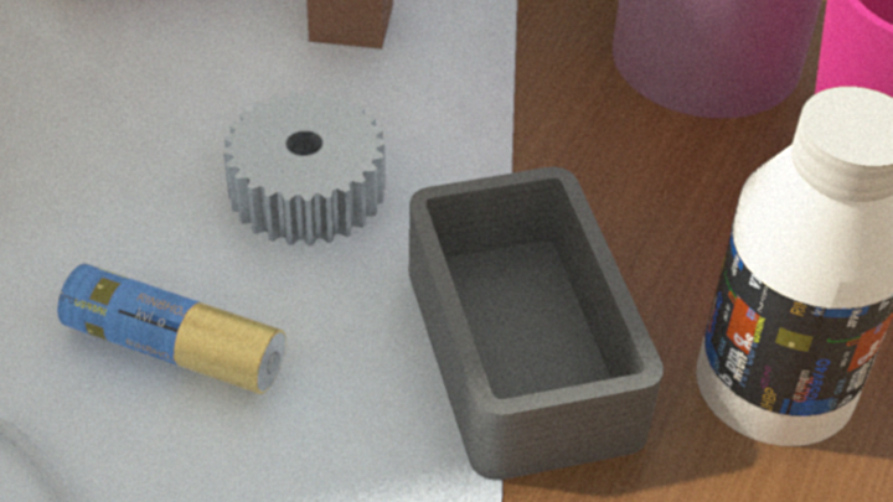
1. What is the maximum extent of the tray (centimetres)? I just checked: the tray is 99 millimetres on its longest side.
9.9
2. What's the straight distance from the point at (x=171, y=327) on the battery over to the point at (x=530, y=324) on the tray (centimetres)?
11.6
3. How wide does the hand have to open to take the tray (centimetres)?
6.4
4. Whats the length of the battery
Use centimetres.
7.5
